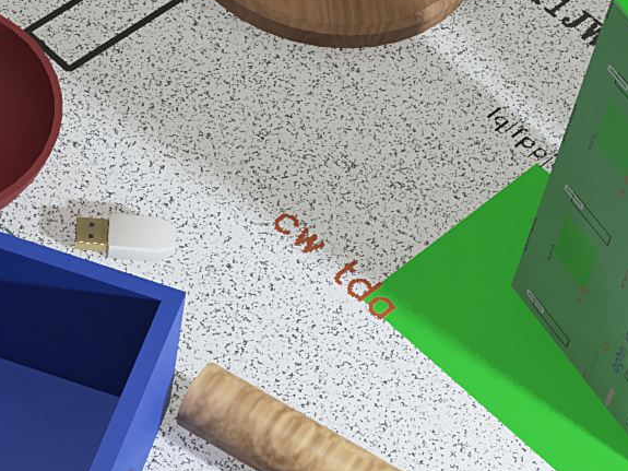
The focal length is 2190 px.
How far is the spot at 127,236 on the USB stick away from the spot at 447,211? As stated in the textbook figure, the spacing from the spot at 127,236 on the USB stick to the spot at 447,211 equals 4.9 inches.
4.9 inches
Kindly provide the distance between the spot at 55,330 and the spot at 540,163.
~8.6 inches
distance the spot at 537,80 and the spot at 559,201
~5 inches
